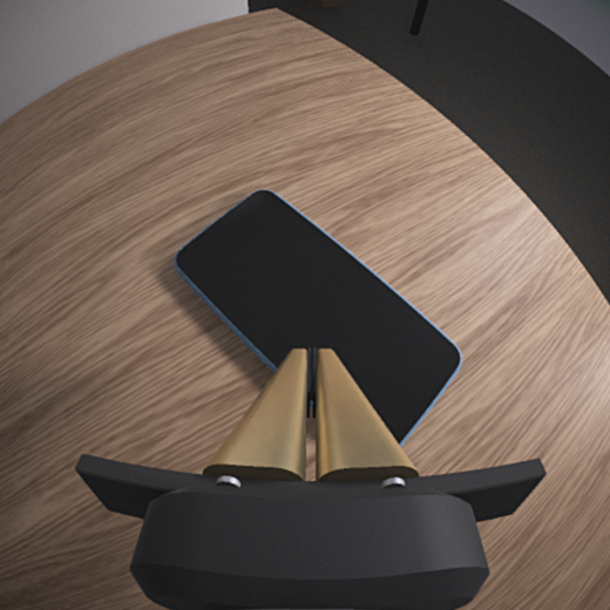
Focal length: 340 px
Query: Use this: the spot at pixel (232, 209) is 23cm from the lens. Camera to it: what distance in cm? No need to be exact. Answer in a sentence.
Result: The spot at pixel (232, 209) has a depth from the camera of 23cm.
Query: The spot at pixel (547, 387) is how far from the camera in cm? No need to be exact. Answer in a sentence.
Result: The camera sees the spot at pixel (547, 387) at a depth of 20cm.
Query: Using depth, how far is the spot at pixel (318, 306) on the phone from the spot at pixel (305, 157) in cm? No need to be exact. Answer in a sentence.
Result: Measured in 3D, the distance from the spot at pixel (318, 306) on the phone to the spot at pixel (305, 157) is 14cm.
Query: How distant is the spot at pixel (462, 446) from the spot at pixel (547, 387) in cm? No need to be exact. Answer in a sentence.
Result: The direct distance between the spot at pixel (547, 387) and the spot at pixel (462, 446) works out to 9cm.
